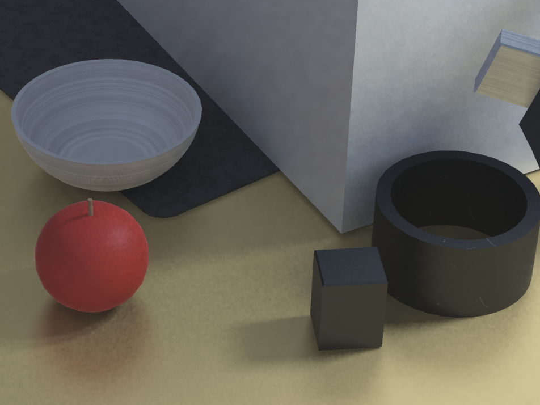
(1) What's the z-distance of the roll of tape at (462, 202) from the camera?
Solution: 39.5 in
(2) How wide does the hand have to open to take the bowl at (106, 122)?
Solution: 4.3 in
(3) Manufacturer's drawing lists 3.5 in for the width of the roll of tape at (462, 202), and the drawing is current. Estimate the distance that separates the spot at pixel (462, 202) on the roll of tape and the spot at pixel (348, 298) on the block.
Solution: 5.2 in
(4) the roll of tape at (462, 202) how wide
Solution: 3.5 in
